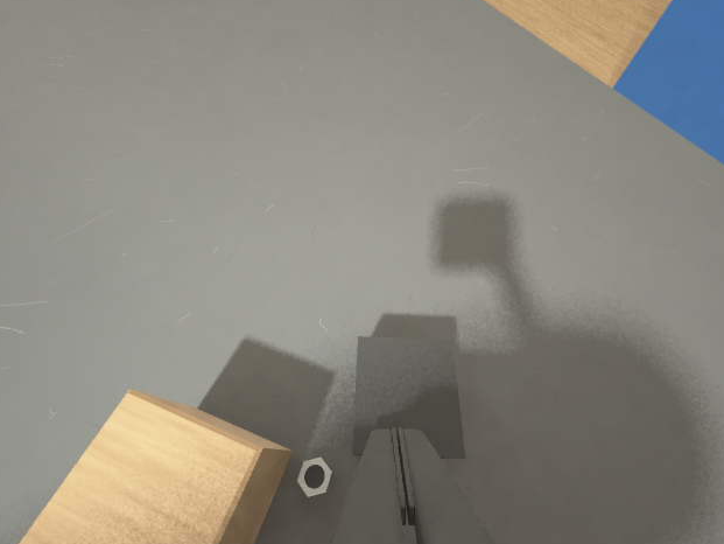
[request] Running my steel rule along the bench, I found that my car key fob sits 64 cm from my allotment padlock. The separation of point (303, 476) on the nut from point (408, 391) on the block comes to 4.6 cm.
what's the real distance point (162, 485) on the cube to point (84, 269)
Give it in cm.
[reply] ~12.6 cm
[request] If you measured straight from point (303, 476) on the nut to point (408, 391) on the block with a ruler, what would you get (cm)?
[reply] 4.6 cm
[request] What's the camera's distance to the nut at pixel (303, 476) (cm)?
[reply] ~10.2 cm
